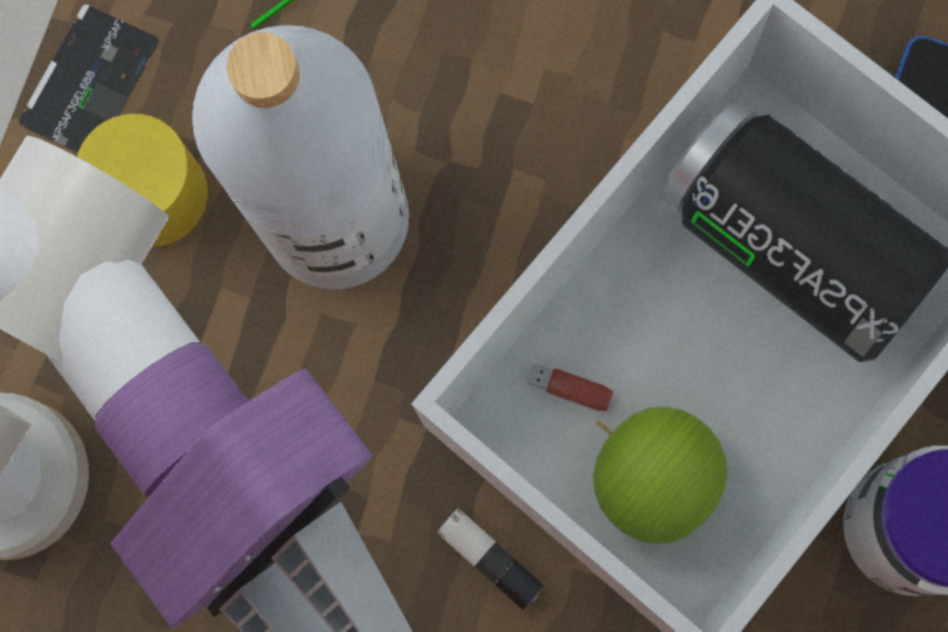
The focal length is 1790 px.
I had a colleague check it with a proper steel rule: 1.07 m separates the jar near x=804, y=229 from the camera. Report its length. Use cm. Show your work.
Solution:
Depth ~ 107.0 cm, as given
Endpoints: (693, 142), (912, 312)
Apparent size = sqrt((912 - 693)**2 + (312 - 142)**2) = 277 px
Real size = depth * apparent size / focal length = 107.0 * 277 / 1790 = 16.6 cm
